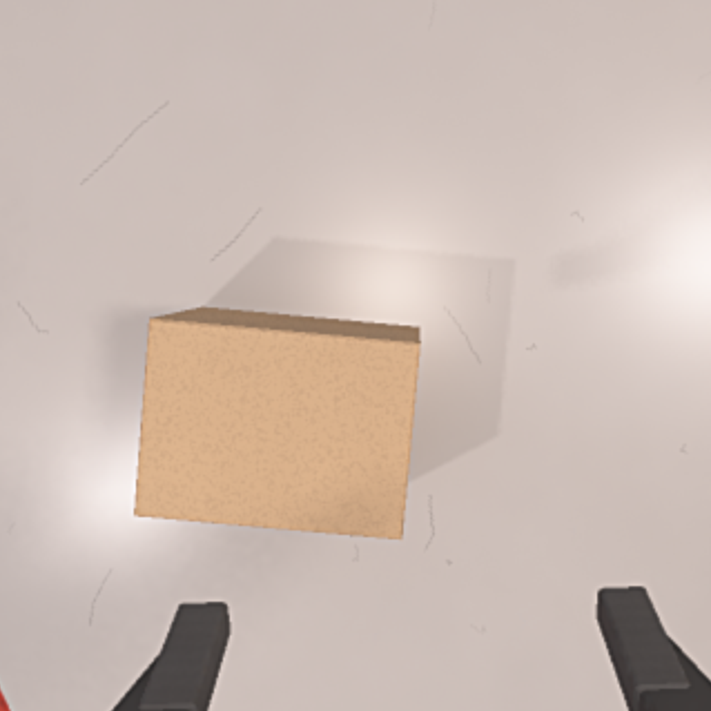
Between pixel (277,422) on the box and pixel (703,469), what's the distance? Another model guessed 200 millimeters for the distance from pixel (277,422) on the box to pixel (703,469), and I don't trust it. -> Approx. 162 millimeters.
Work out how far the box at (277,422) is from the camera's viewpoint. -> Approx. 215 millimeters.
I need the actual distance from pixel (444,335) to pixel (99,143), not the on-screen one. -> Approx. 146 millimeters.
